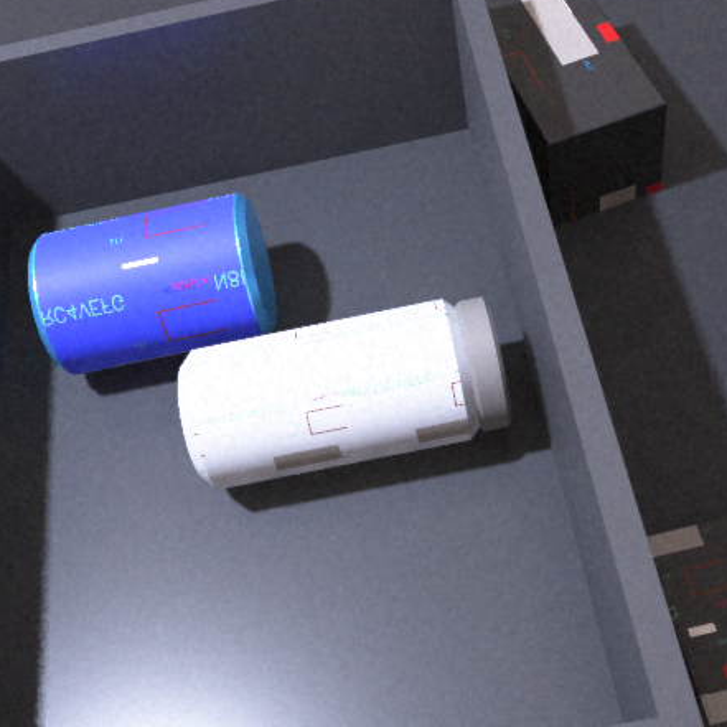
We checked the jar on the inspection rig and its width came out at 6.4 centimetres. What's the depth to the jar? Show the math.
Physical size ≈ 6.4 cm (given)
Opposite edges: (328, 322), (355, 461)
Size in the image = sqrt((355 - 328)^2 + (461 - 322)^2) = 142 px
Focal length ≈ 1140 px
Depth = focal length * physical size / size in the image = 1140 * 6.4 / 142 = 51.4 cm
